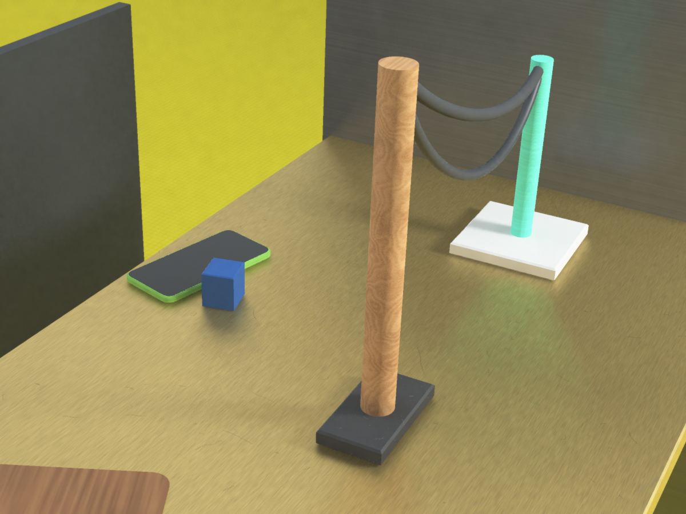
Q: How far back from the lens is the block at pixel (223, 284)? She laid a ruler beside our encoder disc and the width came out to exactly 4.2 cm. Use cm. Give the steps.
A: True size ≈ 4.5 cm
Opposite edges: (201, 281), (244, 287)
Apparent size = sqrt((244 - 201)^2 + (287 - 281)^2) = 43 px
Focal length ≈ 1160 px
Depth = focal length * true size / apparent size = 1160 * 4.5 / 43 = 121.4 cm
